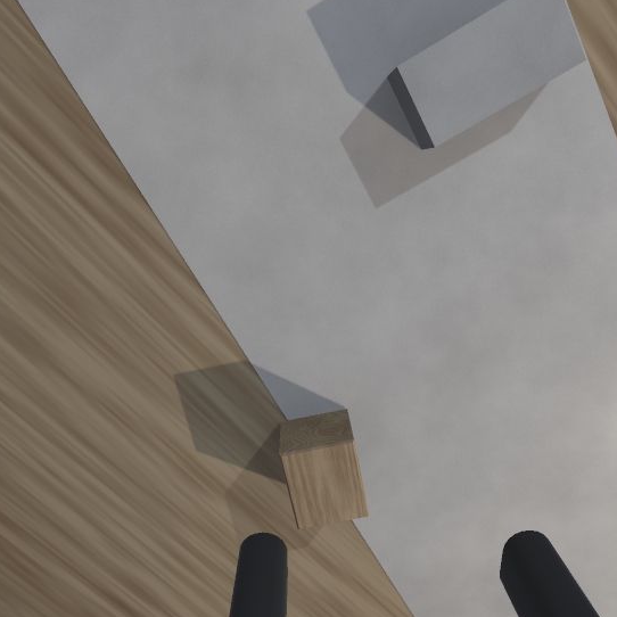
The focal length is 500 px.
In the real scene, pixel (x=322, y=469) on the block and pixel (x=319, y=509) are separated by 2.3 cm, point to point.
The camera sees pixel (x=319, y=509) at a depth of 25.1 cm.
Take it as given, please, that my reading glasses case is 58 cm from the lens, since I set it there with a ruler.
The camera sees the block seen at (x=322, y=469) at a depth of 24.5 cm.
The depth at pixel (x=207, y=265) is 25.2 cm.
